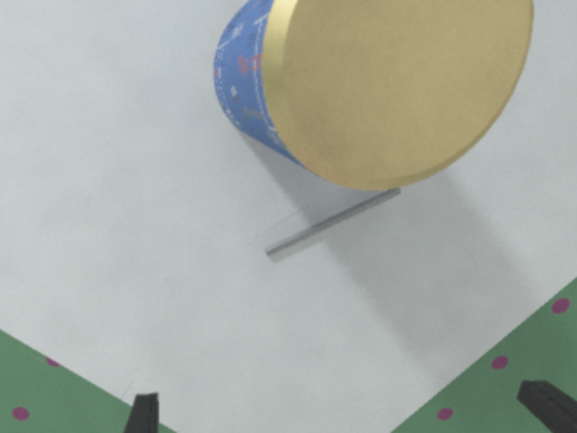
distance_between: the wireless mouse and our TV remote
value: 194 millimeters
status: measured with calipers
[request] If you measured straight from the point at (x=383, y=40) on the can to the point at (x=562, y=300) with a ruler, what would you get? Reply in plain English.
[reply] Close to 266 millimeters.
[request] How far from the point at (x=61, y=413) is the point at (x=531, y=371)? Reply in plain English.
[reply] Roughly 315 millimeters.
